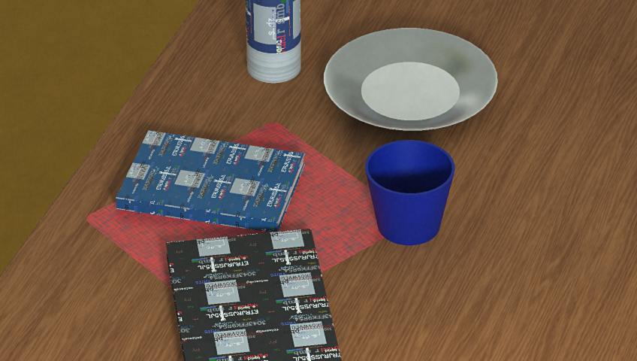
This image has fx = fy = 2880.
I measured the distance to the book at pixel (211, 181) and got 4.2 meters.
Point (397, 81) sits 4.42 meters from the camera.
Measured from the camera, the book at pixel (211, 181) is 4.2 meters away.
